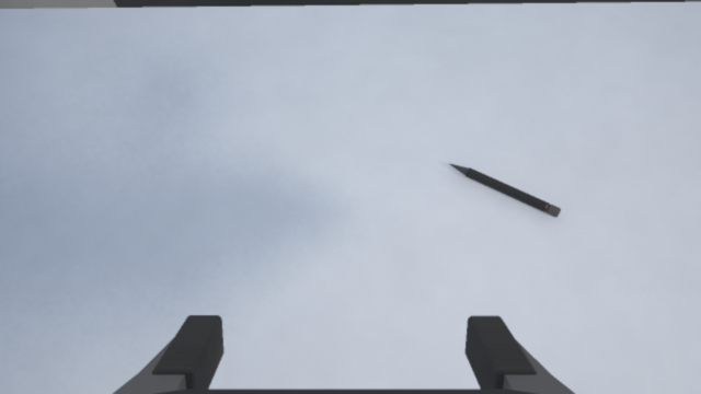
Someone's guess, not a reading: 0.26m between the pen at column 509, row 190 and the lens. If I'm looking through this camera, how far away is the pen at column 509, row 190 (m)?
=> 0.35m.
